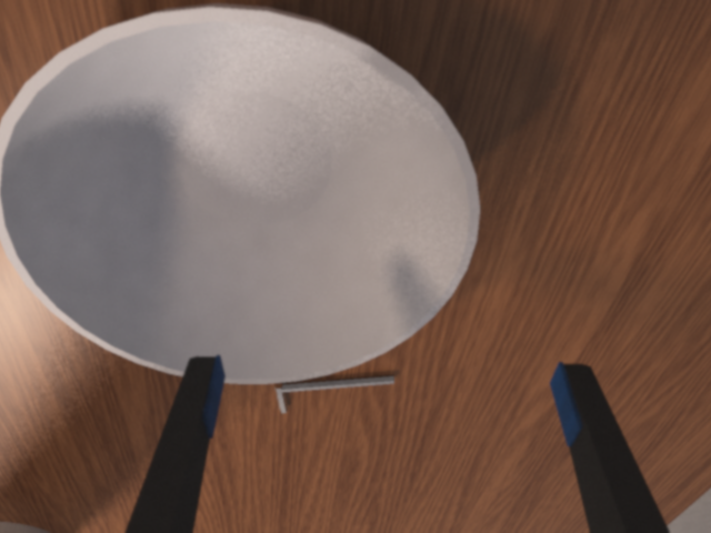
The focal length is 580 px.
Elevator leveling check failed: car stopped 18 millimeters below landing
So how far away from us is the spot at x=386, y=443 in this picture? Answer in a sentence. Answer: The range from the camera to the spot at x=386, y=443 is 354 millimeters.
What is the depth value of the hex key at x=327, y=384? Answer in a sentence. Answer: The z-distance from the camera to the hex key at x=327, y=384 is 300 millimeters.
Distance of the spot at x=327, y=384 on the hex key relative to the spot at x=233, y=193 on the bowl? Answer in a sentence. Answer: Going straight from the spot at x=233, y=193 on the bowl to the spot at x=327, y=384 on the hex key covers 129 millimeters.
